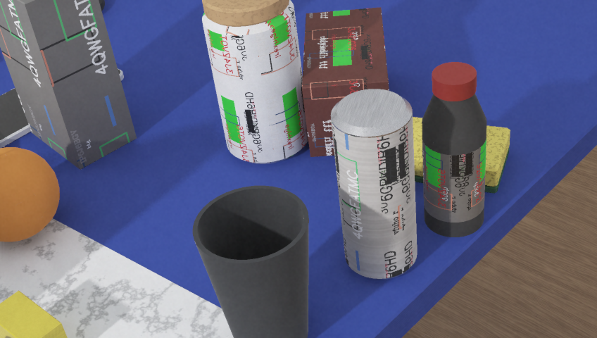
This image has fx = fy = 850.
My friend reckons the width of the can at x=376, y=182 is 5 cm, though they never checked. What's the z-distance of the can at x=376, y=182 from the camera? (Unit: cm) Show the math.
Physical span: about 5.1 cm
Endpoints: (338, 186), (414, 182)
Span in the image = sqrt((414 - 338)^2 + (186 - 182)^2) = 76 px
Distance from the camera = focal length * physical span / span in the image = 850 * 5.1 / 76 = 57.0 cm
